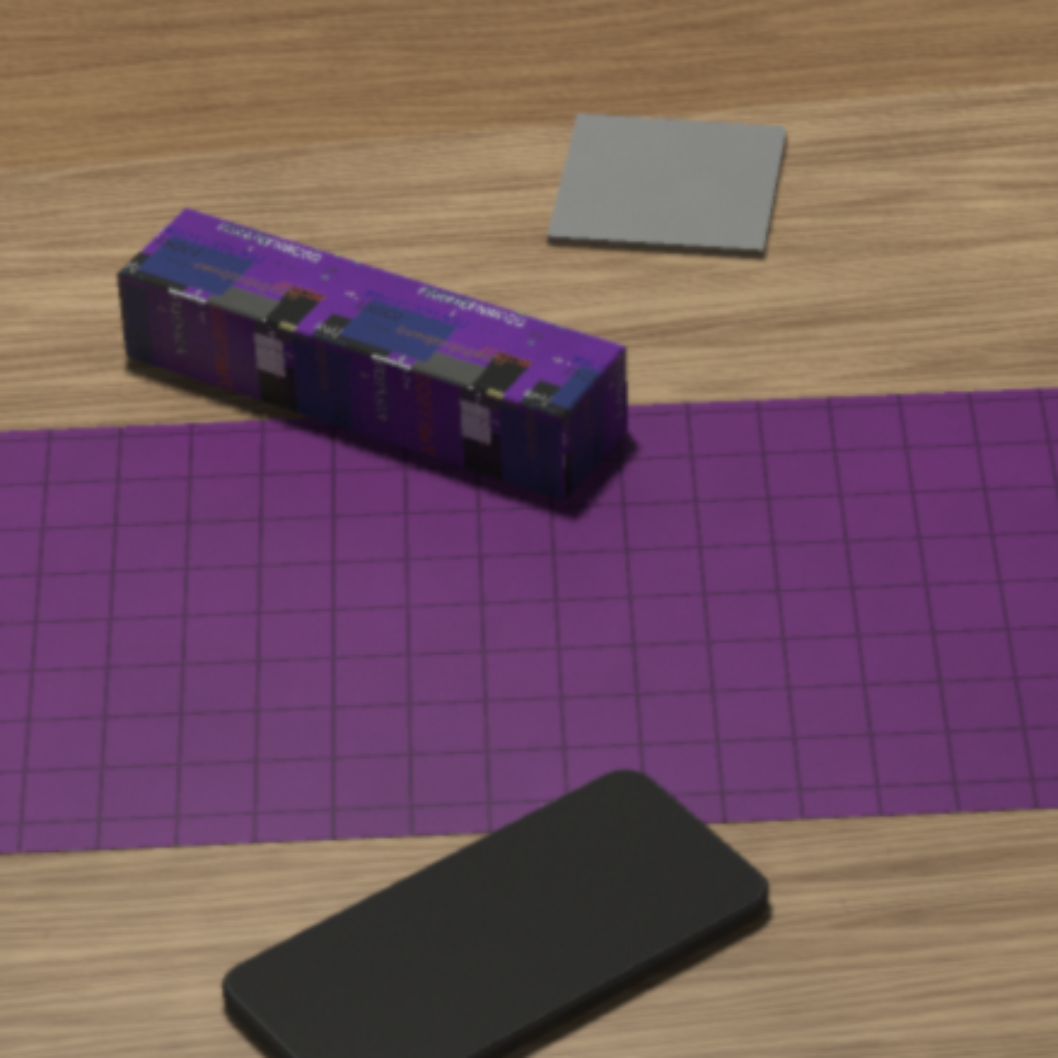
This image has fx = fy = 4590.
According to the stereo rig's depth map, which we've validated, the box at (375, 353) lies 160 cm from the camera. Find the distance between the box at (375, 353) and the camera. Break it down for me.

Depth = 160.0 cm (from the question)
There's nothing to calculate: the depth is 160.0 cm.
